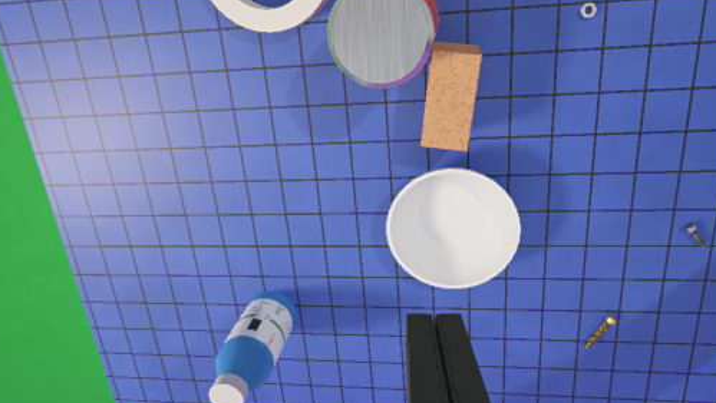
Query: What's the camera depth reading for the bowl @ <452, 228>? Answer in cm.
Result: 49.3 cm
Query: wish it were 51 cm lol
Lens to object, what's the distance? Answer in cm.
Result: 49.3 cm
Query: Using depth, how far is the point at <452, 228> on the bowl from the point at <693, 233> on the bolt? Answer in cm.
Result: 20.4 cm
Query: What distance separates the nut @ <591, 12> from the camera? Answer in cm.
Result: 40.7 cm
